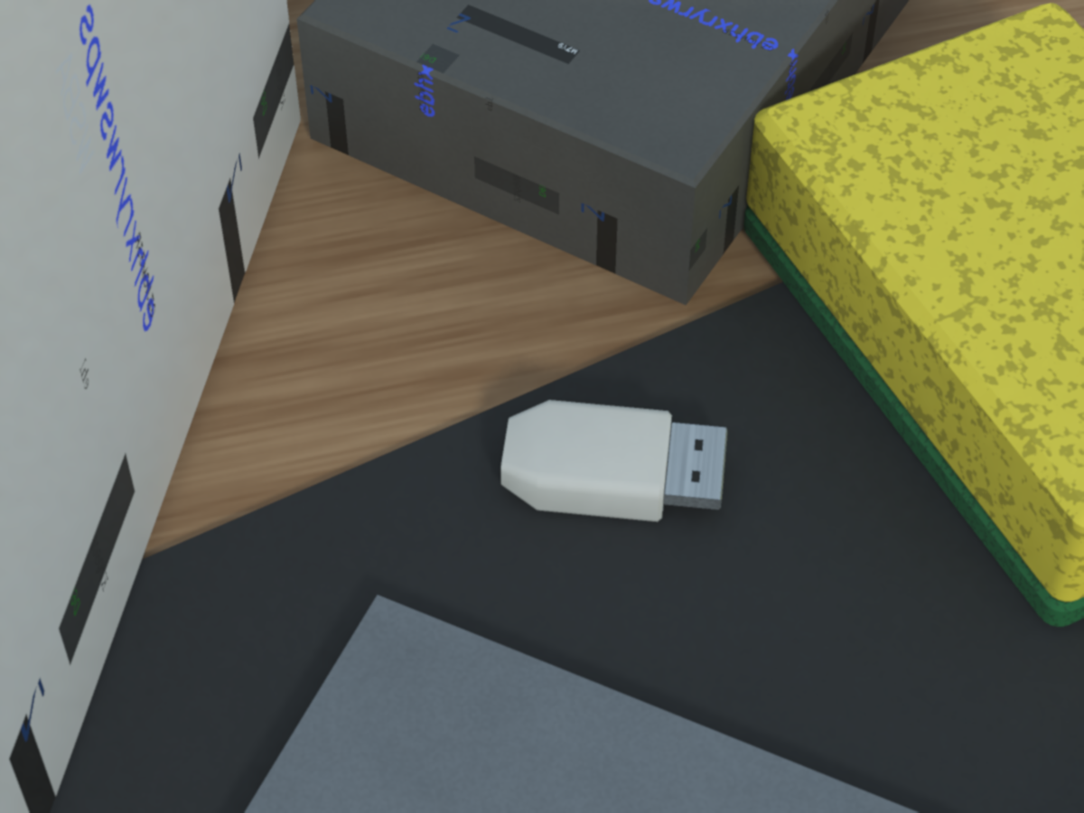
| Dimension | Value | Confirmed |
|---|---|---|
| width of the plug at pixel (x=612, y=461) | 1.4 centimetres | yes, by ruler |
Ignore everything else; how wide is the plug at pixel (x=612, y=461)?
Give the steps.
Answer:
Physical size ≈ 1.4 cm (your figure)
Answer: 1.4 cm
